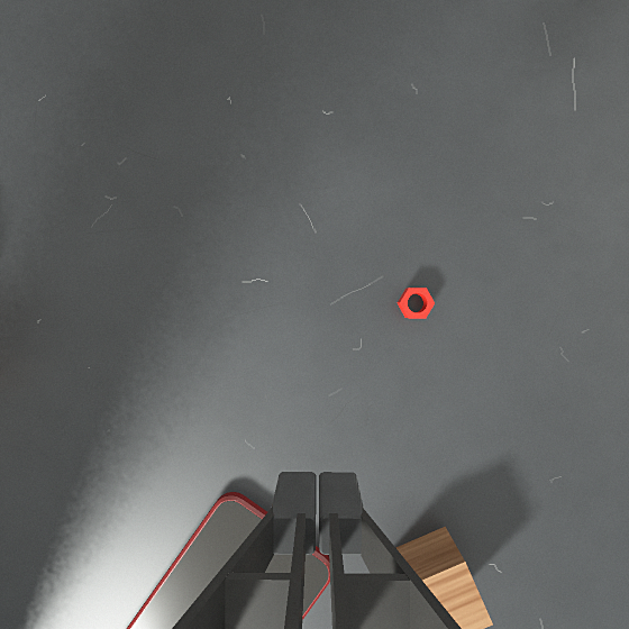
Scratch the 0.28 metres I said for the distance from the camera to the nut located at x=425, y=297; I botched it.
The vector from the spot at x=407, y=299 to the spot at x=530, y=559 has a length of 0.16 metres.
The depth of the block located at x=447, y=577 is 0.207 metres.
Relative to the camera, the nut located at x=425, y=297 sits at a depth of 0.229 metres.
